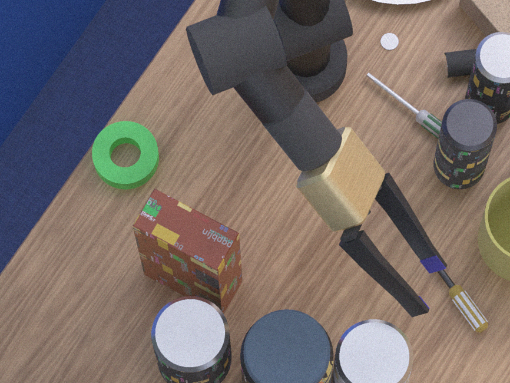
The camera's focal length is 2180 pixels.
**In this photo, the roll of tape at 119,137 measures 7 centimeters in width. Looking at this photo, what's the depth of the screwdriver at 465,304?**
The camera is 228 centimeters from the screwdriver at 465,304.

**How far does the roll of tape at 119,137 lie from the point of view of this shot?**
The depth is 233 centimeters.

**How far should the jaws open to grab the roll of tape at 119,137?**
7 centimeters

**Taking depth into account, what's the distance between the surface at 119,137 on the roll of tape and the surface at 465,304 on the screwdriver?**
41 centimeters

